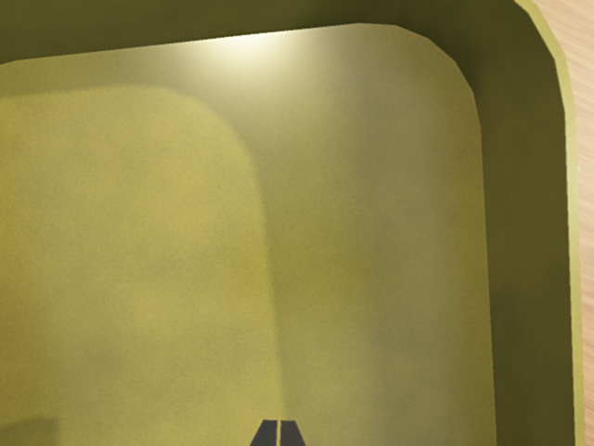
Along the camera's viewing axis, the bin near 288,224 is 16.7 cm out.
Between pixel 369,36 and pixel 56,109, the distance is 10.1 cm.
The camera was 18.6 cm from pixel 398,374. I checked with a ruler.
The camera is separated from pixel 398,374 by 18.6 cm.
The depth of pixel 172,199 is 18.1 cm.
